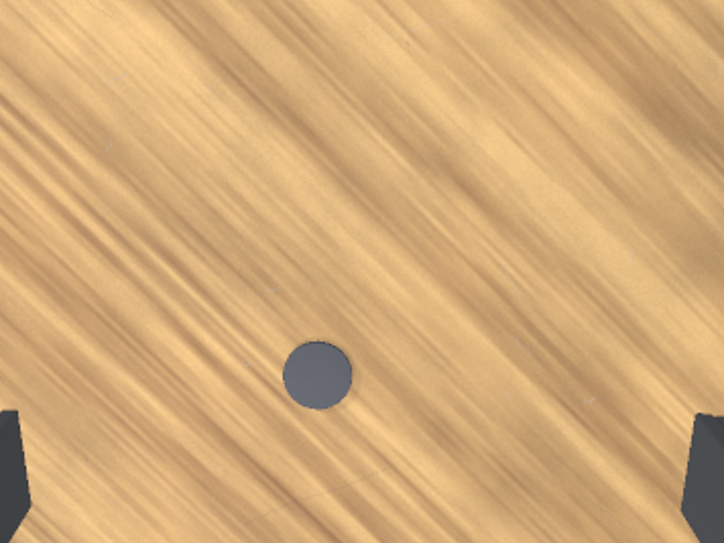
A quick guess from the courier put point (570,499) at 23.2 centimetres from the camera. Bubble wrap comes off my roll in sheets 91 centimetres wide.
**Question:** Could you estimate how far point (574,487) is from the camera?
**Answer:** Roughly 25.4 centimetres.

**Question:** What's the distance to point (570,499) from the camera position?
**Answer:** 25.5 centimetres or so.

